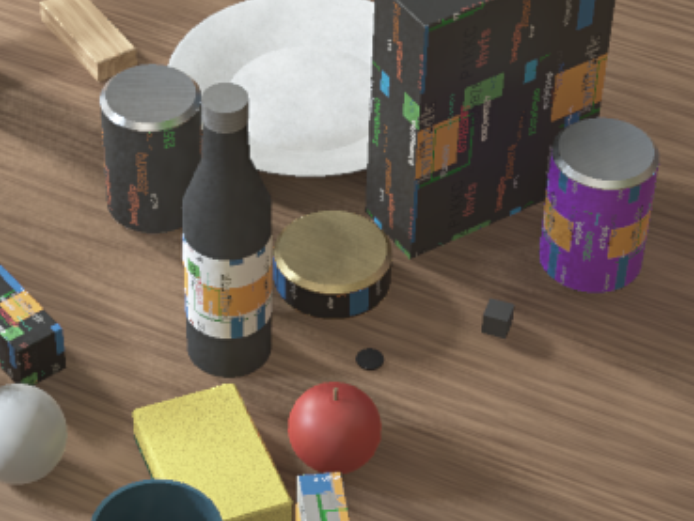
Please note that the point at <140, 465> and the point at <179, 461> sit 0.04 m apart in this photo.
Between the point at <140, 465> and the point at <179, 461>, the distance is 0.04 m.
